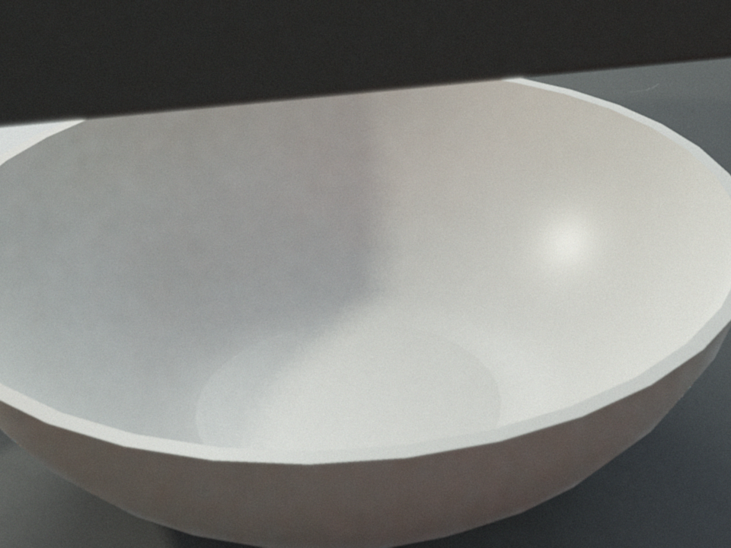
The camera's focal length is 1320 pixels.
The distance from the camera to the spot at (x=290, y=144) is 32.8 cm.
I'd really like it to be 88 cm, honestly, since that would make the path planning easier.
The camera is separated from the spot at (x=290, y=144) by 32.8 cm.
